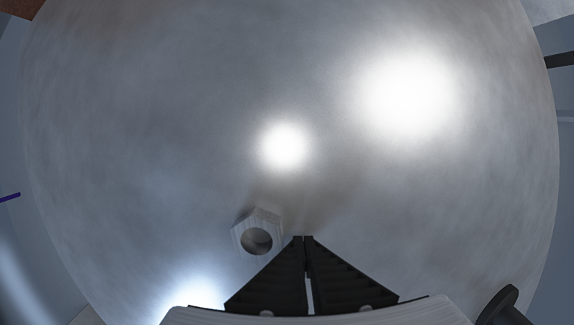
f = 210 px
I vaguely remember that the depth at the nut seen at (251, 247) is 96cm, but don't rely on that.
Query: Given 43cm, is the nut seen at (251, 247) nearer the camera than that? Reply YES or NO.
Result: YES
